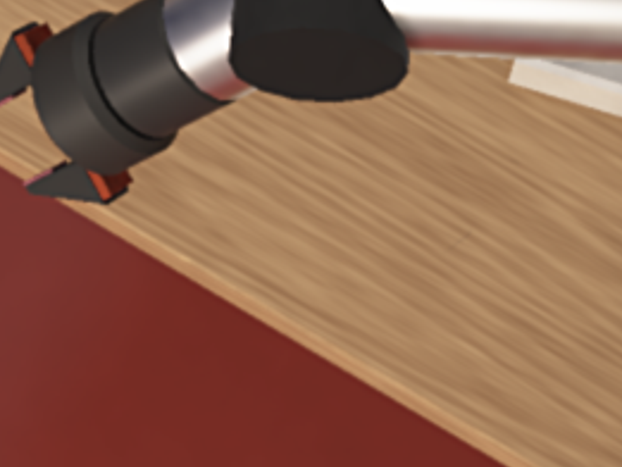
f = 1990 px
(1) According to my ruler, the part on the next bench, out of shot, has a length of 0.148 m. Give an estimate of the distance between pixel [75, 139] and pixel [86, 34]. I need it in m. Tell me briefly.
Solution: In the real scene, pixel [75, 139] and pixel [86, 34] are separated by 0.05 m, point to point.
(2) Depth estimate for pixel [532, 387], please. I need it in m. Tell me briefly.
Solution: Measured from the camera, pixel [532, 387] is 1.097 m away.
